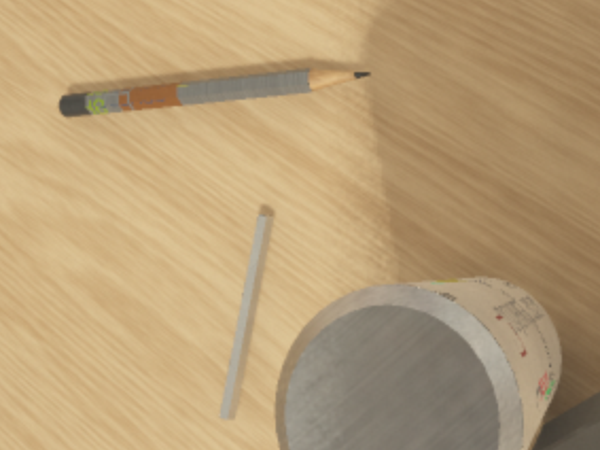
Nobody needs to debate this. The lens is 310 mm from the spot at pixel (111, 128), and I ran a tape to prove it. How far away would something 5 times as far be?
1550 mm

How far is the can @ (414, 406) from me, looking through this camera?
149 mm

